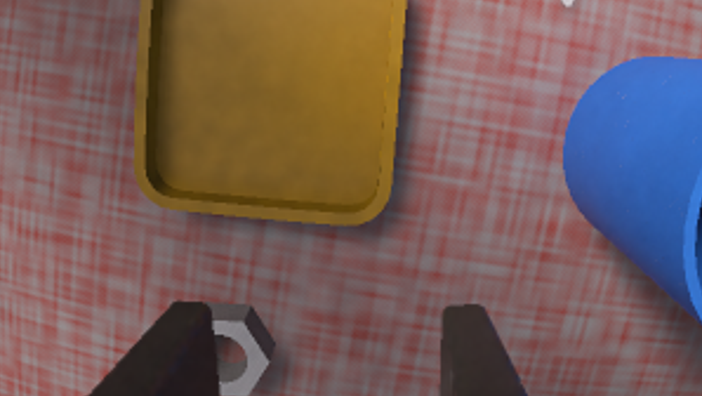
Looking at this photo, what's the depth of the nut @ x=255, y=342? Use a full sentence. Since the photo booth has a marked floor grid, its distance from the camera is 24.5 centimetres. Measured from the camera, the nut @ x=255, y=342 is 24.5 centimetres away.
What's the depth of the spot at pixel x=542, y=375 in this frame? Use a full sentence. The range from the camera to the spot at pixel x=542, y=375 is 26.3 centimetres.
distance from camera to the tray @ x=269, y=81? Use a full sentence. In camera coordinates, the tray @ x=269, y=81 has a depth of 23.6 centimetres.
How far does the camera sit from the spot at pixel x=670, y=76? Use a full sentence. The z-distance from the camera to the spot at pixel x=670, y=76 is 18.1 centimetres.
